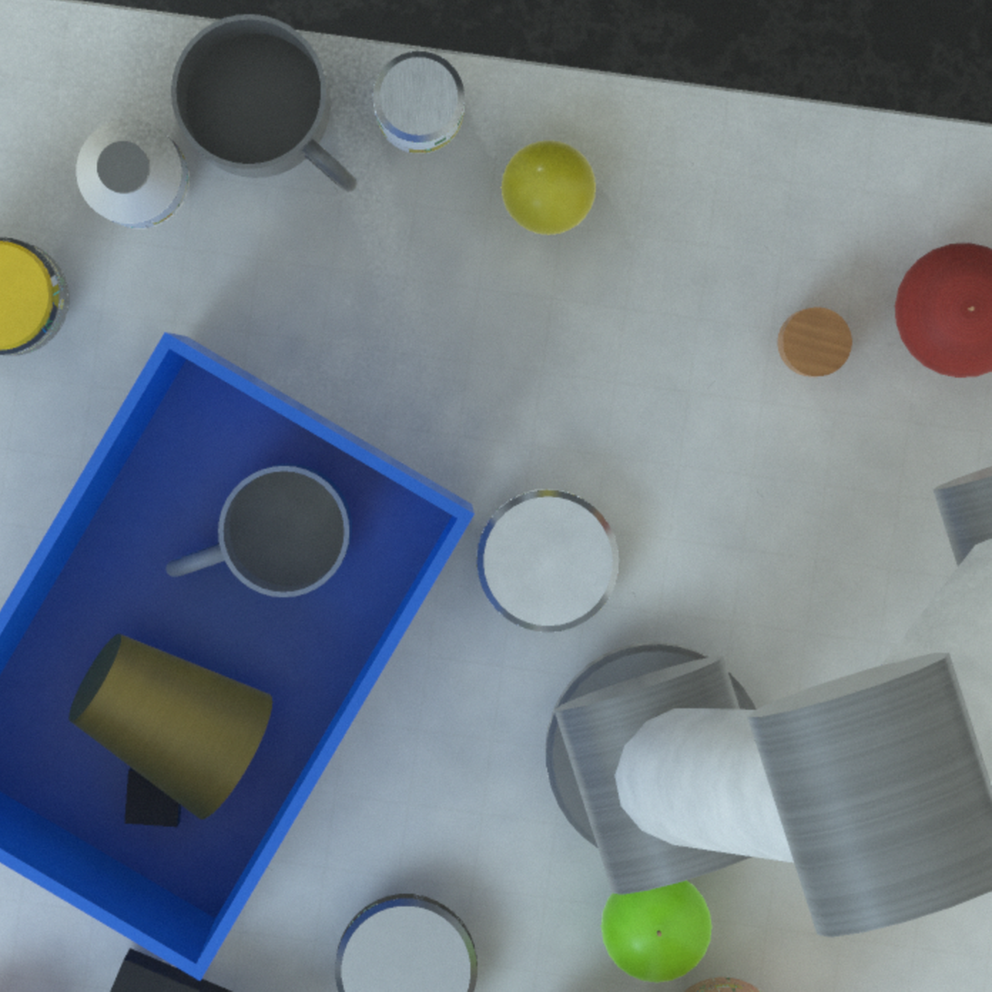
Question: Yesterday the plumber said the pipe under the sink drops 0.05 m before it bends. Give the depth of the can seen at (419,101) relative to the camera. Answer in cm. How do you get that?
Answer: Physical size ≈ 5.2 cm
Edges: (374, 102), (463, 102)
Size in pixels = 463 − 374 = 89 px
Focal length ≈ 4540 px
Depth = focal length × physical size ÷ size in pixels = 4540 × 5.2 ÷ 89 = 265.3 cm
